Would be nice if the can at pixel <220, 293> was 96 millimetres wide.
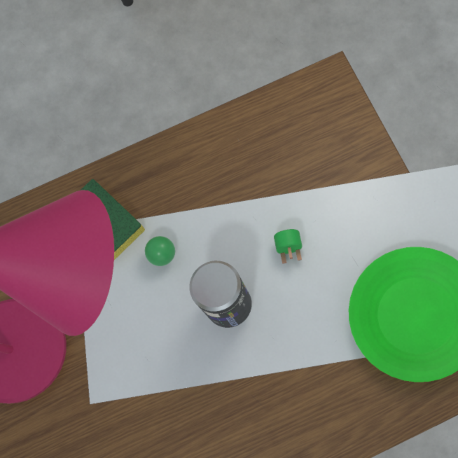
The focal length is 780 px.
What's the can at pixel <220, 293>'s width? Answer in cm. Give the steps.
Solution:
Distance from the camera ≈ 97.7 cm
Opposite edges: (202, 311), (240, 277)
Size in pixels = √((240 - 202)² + (311 - 277)²) = 51 px
True size = distance from the camera · size in pixels / focal length = 97.7 · 51 / 780 = 6.4 cm
